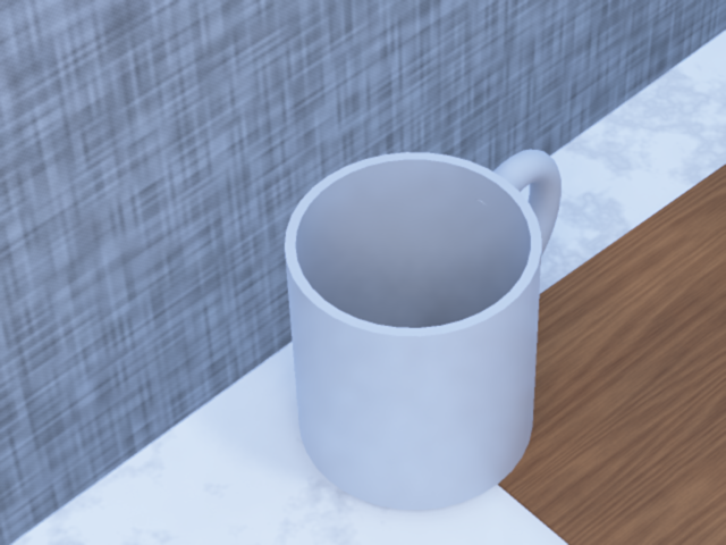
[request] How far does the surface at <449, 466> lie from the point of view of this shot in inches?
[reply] 23 in
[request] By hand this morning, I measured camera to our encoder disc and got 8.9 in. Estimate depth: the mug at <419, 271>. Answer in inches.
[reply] 24.6 in
